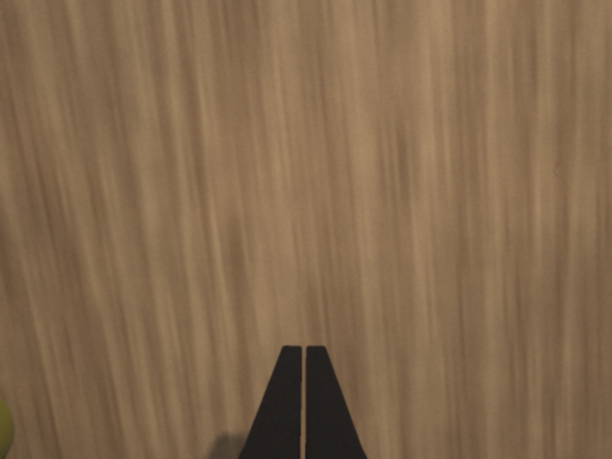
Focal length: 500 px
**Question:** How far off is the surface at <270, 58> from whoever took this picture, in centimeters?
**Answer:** It's 19.7 cm away.

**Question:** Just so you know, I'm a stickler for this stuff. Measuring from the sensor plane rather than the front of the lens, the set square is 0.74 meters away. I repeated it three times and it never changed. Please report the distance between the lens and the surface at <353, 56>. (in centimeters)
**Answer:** 19.7 cm.

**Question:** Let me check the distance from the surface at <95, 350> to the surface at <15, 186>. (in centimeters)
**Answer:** It comes to 7.6 cm.

